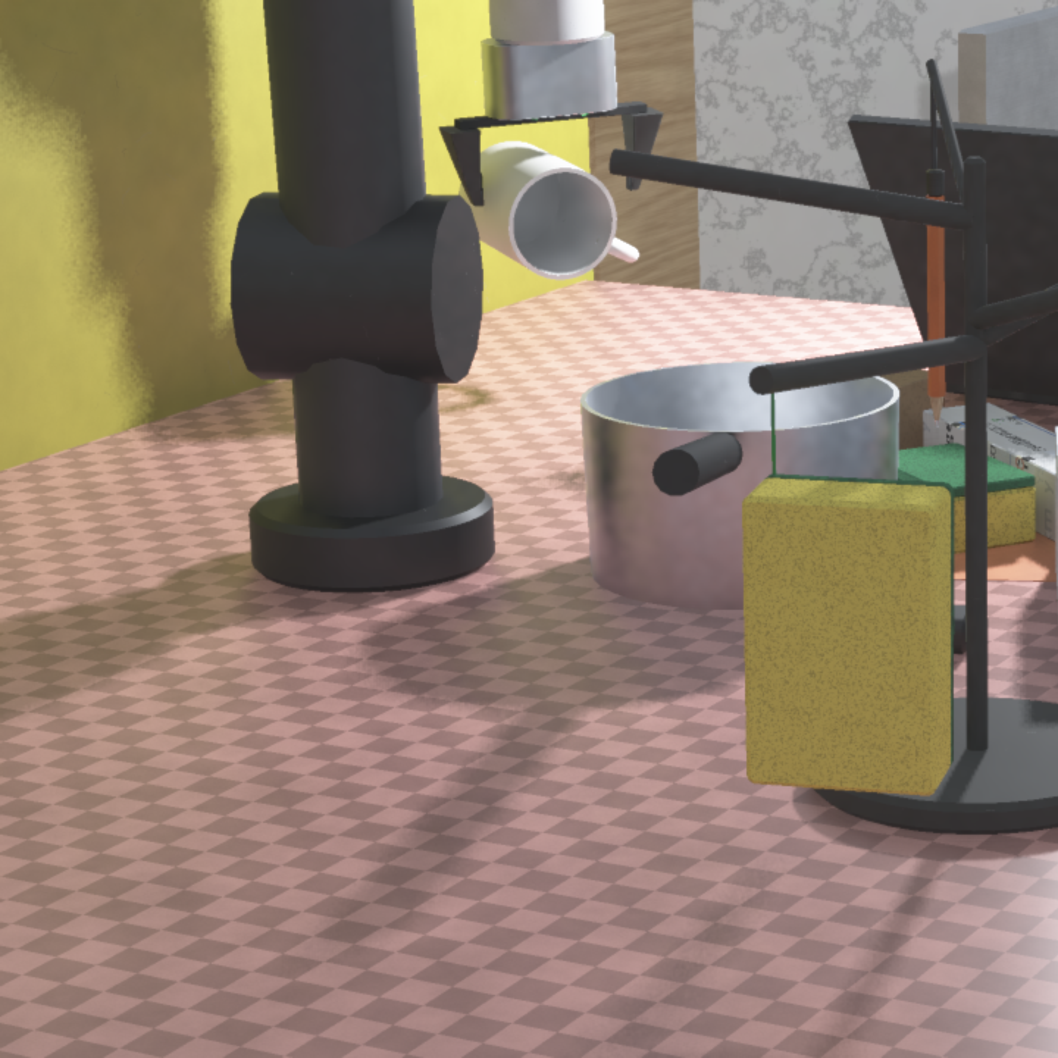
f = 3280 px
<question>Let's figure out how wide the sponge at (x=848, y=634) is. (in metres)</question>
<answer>0.08</answer>
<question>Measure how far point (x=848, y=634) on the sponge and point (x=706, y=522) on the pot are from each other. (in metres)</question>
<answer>0.46</answer>
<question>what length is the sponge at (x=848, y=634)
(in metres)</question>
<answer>0.12</answer>
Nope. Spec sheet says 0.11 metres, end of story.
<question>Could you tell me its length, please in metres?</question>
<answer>0.11</answer>
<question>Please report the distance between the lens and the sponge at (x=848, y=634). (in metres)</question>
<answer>1.14</answer>
